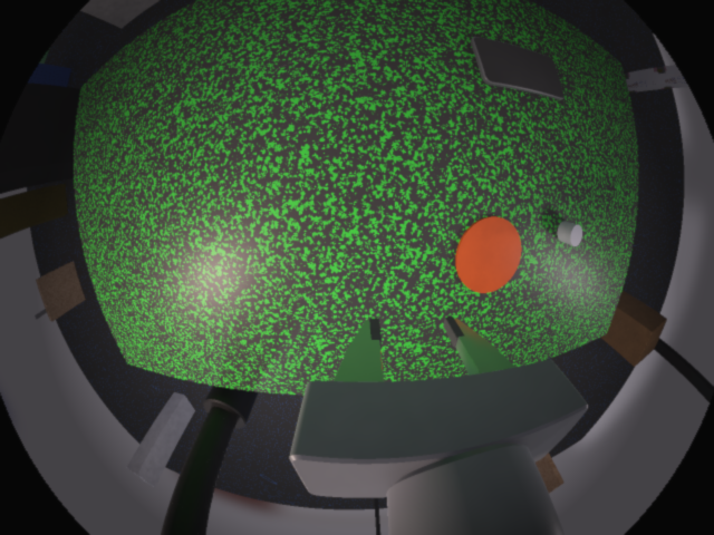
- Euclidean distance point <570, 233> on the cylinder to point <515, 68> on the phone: 21.9 centimetres
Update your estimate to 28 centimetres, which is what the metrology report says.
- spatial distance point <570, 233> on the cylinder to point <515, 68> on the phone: 28 centimetres
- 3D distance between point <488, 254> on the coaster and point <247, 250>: 35.3 centimetres
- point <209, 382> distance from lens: 41 centimetres
